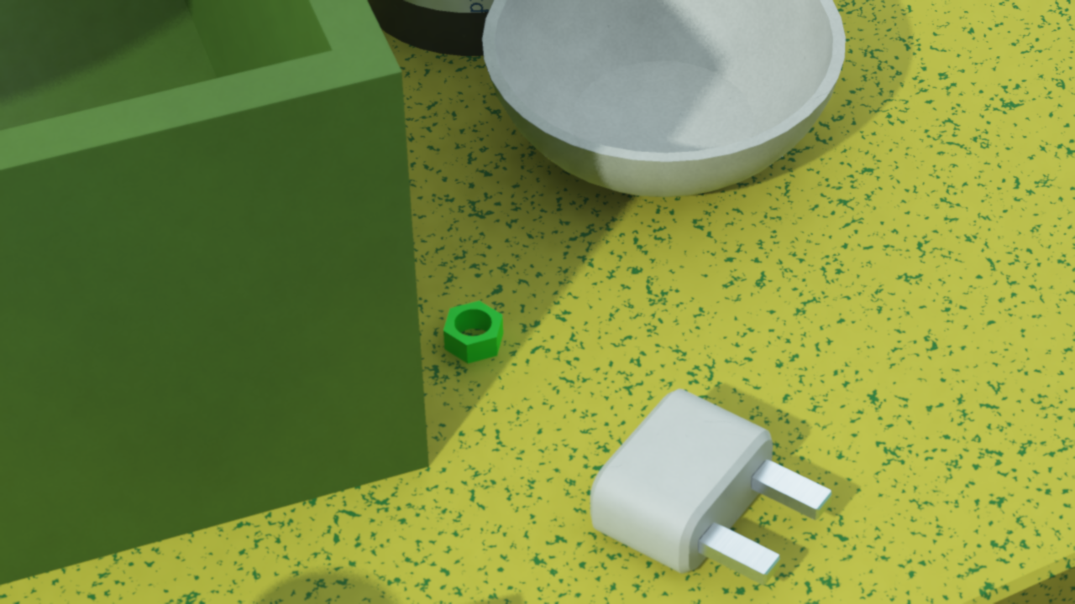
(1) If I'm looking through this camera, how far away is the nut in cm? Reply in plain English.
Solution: The depth is 69.6 centimeters.
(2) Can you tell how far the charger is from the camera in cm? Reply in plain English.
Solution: I'd estimate 63.7 centimeters.
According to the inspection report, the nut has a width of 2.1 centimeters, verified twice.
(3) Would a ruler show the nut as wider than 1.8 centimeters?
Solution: yep
